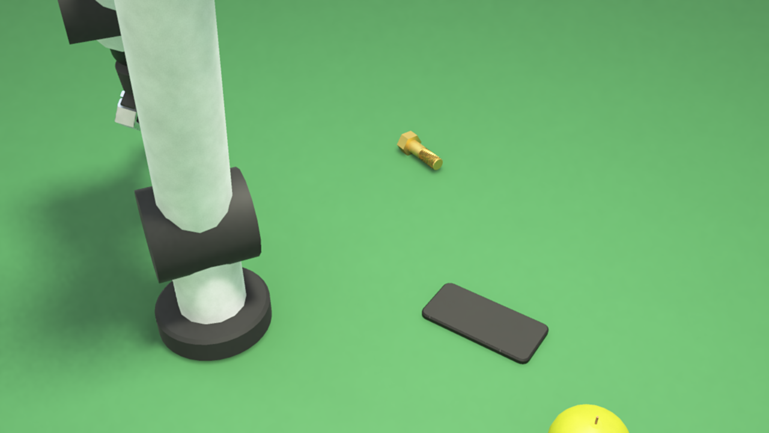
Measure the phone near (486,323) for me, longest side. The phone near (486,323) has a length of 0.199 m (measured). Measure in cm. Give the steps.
Actual span: about 19.9 cm (given)
Answer: 19.9 cm
